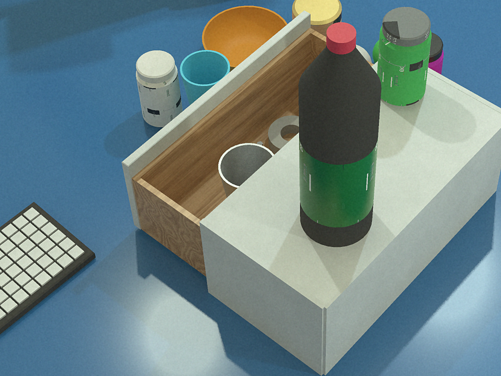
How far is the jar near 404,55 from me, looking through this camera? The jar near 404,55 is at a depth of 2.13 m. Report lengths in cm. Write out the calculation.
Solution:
Distance from the camera = 213.0 cm (from the question)
There's nothing to calculate: the depth is 213.0 cm.
